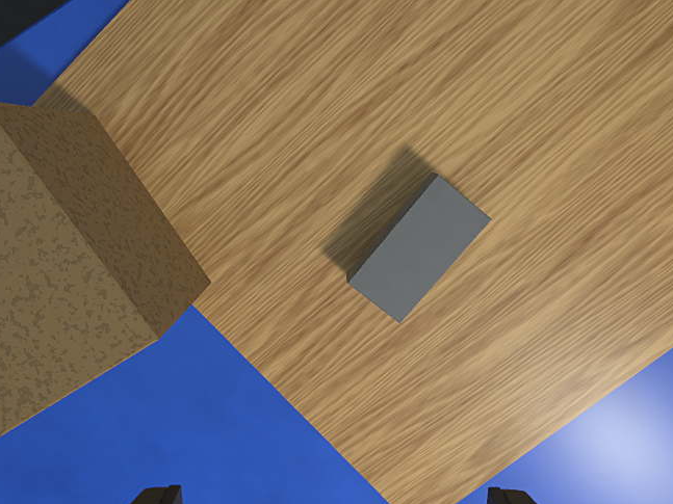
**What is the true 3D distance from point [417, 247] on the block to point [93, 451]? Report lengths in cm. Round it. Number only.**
22

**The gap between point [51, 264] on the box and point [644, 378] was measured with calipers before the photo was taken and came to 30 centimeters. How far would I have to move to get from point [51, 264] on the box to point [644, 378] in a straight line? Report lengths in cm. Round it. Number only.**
30

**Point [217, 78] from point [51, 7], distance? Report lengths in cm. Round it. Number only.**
79

